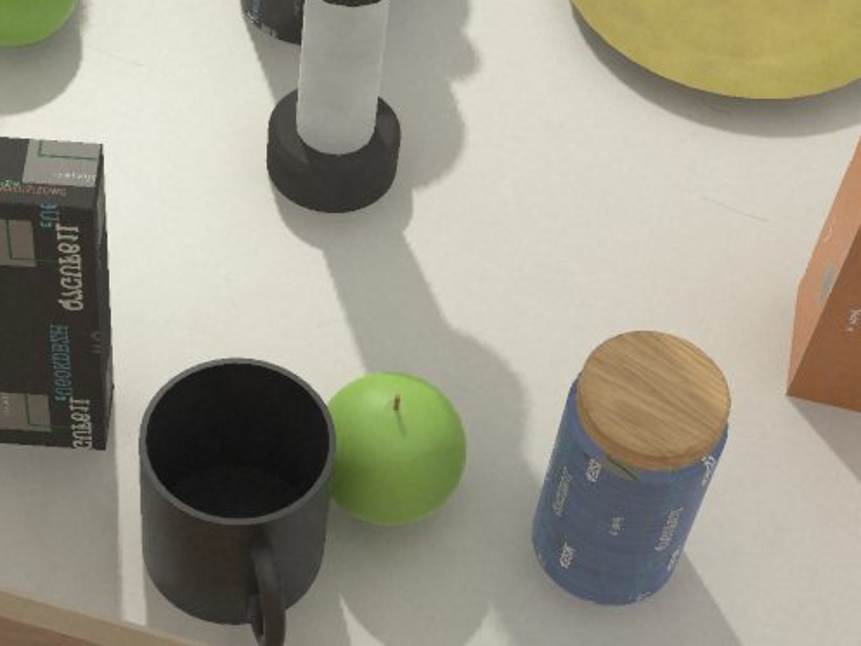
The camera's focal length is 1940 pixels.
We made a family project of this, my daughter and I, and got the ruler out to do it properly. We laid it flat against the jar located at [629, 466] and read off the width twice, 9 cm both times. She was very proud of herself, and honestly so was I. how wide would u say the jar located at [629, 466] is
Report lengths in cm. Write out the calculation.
Real size = 9.0 cm (your figure)
Answer: 9.0 cm
